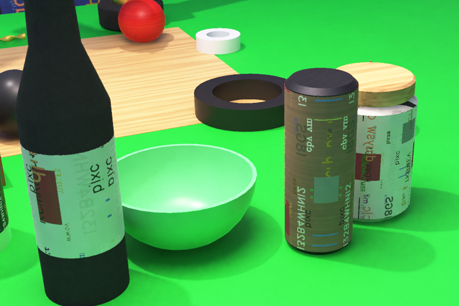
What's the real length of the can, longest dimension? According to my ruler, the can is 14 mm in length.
Roughly 13.9 cm. The 14 mm figure must have the wrong number or unit.
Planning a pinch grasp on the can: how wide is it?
Approx. 5.2 cm
